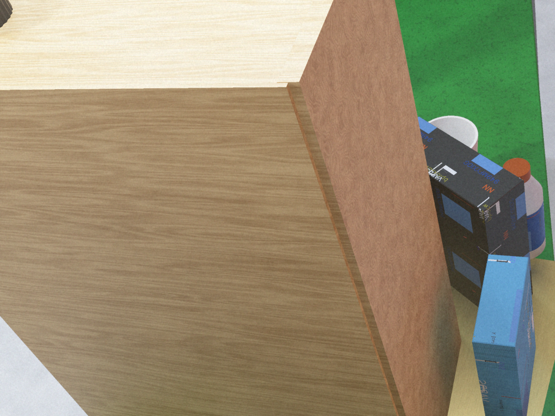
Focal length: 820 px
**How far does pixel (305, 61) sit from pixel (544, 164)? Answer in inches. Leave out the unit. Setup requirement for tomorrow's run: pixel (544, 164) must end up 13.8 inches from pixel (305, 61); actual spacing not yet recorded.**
28.5

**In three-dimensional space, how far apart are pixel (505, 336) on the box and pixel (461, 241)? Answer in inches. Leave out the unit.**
6.7

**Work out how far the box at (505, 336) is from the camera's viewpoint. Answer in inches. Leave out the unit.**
29.7

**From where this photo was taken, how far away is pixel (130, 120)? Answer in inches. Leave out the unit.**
20.3

